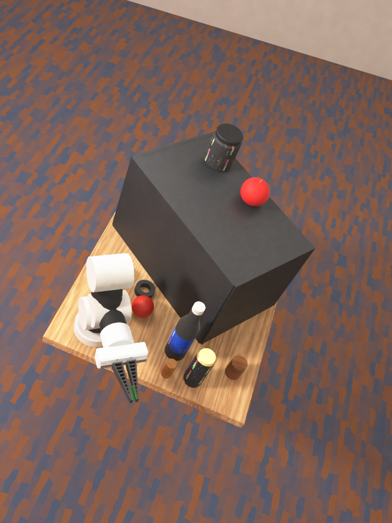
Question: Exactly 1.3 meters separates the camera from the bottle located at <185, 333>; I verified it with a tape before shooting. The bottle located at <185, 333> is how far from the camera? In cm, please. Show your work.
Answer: Distance = 130.0 cm (as stated)
There's nothing to calculate: the depth is 130.0 cm.
